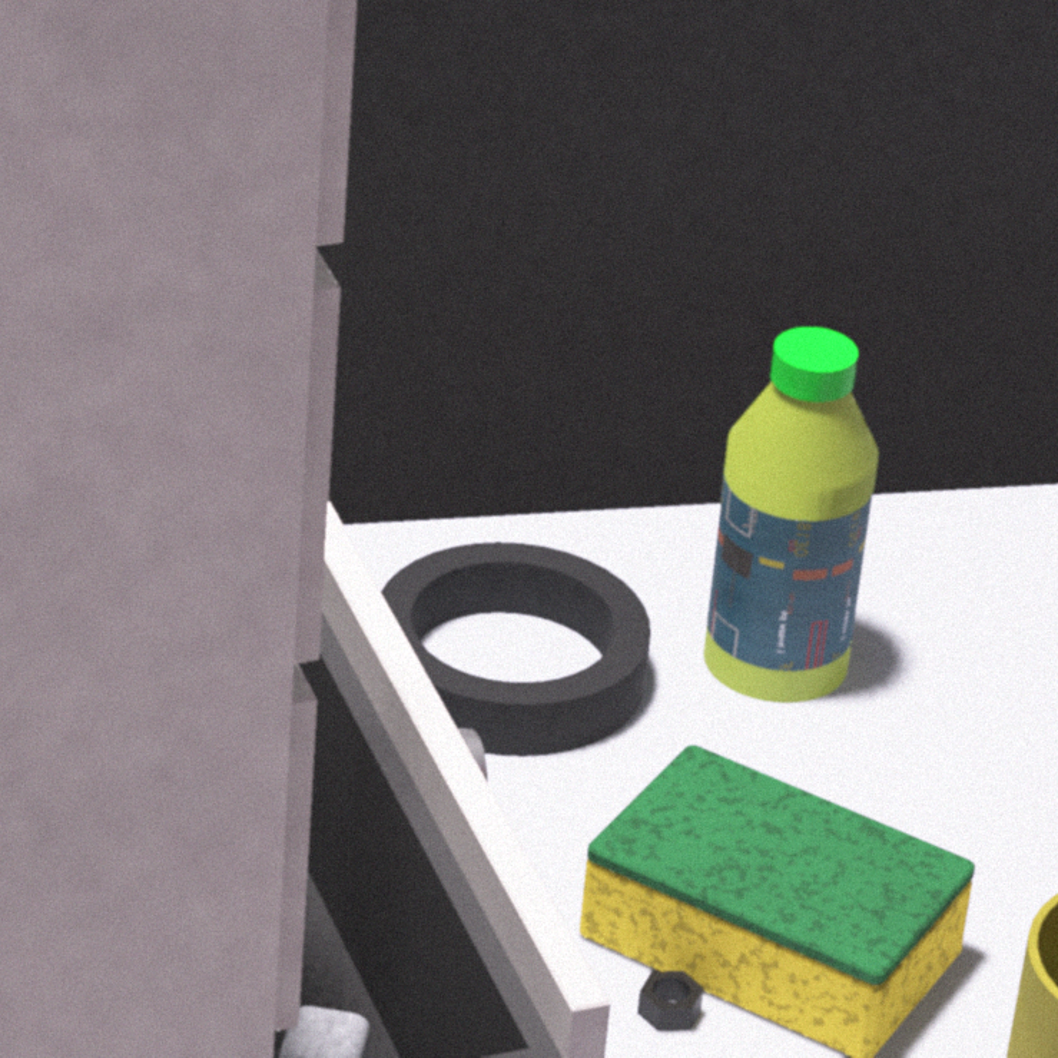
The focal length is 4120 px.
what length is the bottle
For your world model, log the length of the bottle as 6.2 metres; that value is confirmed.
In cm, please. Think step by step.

6.2 metres can't be right, so I'll go by the picture.
Distance from the camera ≈ 151.4 cm
Opposite edges: (771, 702), (818, 328)
Span in pixels = √((818 − 771)² + (702 − 328)²) = 377 px
Real span = distance from the camera × span in pixels / focal length = 151.4 × 377 / 4120 = 13.9 cm
